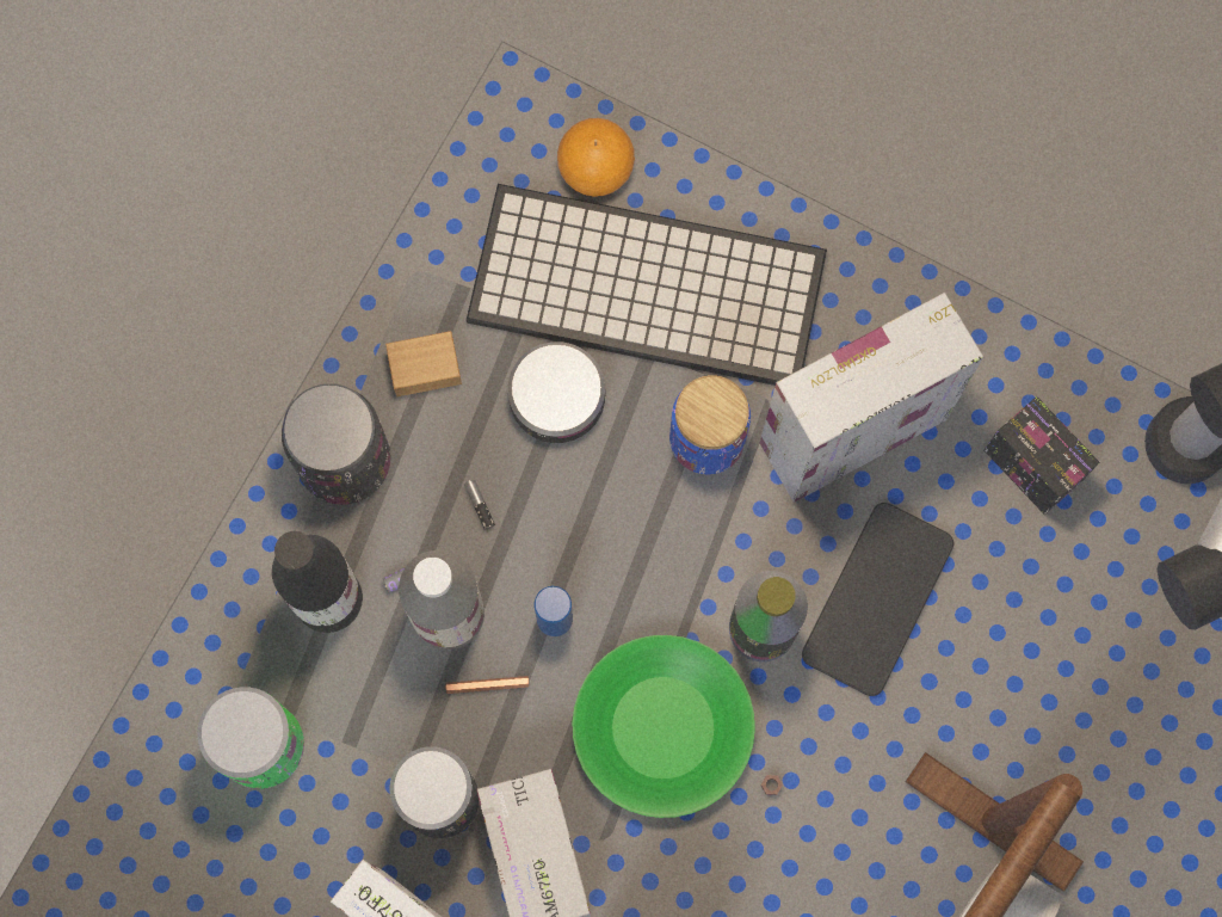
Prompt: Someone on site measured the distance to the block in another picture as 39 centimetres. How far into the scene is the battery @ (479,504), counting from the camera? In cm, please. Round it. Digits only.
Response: 206

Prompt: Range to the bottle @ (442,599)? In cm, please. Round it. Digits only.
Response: 189

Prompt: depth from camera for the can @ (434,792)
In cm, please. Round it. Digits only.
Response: 190

